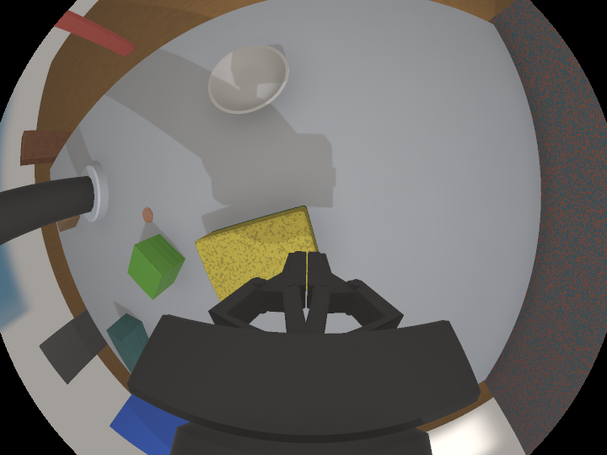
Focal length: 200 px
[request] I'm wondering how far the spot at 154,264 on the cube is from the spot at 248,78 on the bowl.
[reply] About 0.209 m apart.
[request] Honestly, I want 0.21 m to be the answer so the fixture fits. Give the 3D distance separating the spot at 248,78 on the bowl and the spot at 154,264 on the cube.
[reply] My estimate is 0.209 m.
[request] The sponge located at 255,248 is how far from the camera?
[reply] The depth is 0.157 m.
